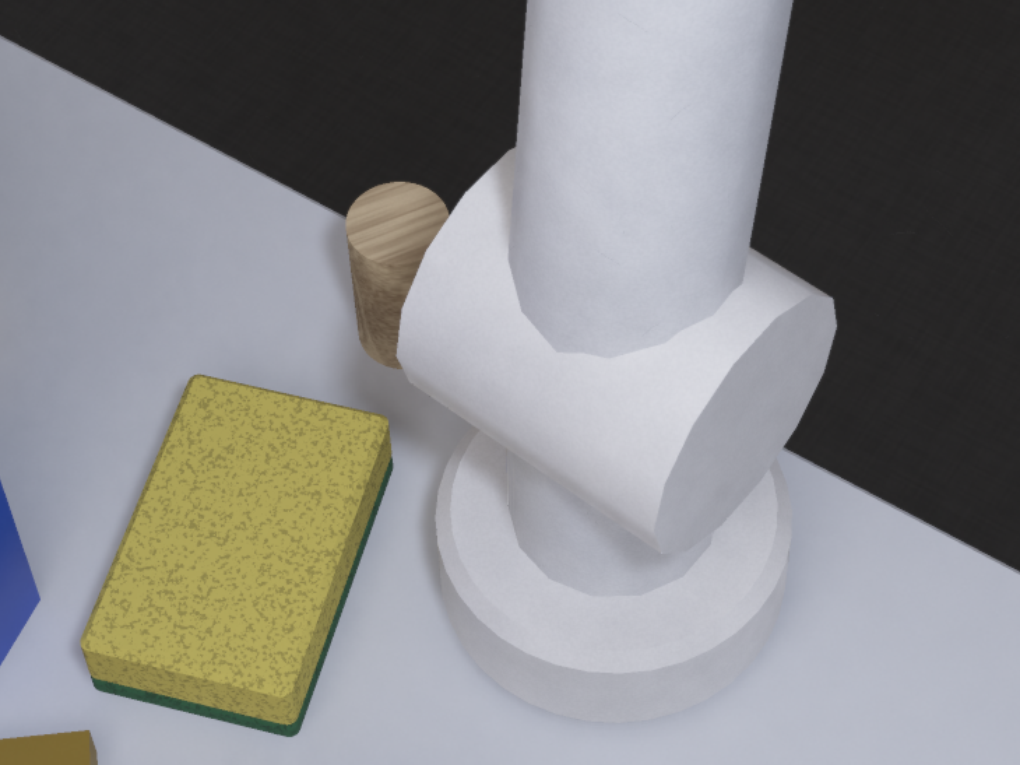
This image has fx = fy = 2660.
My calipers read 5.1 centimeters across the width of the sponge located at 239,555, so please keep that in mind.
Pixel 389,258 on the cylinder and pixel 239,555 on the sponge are 7.6 centimeters apart.
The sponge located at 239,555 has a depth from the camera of 58.5 centimeters.
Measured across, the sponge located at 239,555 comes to 5.1 centimeters.
